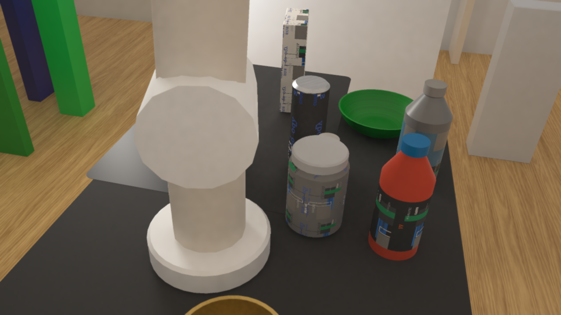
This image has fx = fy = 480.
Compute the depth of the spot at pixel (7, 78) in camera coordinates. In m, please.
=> Approximately 1.891 meters.
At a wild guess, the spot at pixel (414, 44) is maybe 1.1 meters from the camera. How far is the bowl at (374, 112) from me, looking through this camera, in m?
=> Approximately 0.87 meters.
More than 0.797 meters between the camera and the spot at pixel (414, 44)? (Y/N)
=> Y.
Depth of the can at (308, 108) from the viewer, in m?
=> Approximately 0.664 meters.
